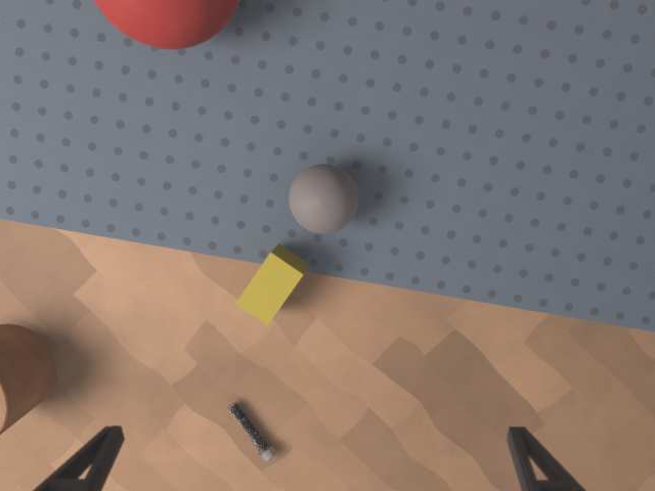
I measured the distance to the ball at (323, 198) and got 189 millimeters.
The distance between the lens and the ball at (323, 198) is 189 millimeters.
